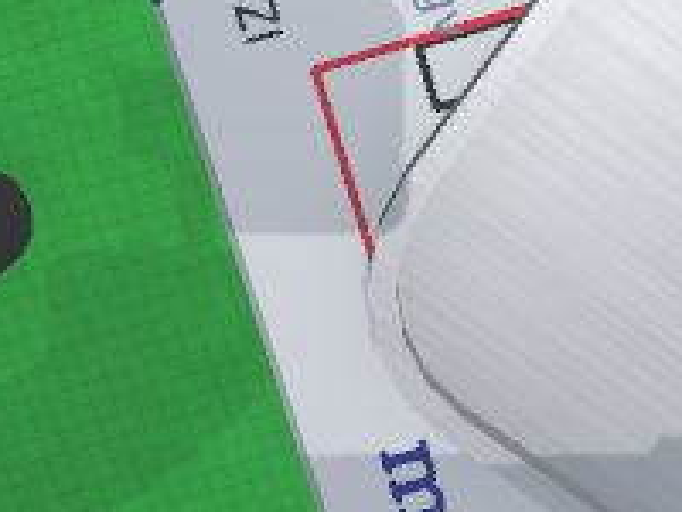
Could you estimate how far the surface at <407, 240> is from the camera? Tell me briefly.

258 millimeters or so.

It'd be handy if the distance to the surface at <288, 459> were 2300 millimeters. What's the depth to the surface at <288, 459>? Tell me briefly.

1097 millimeters from the camera.

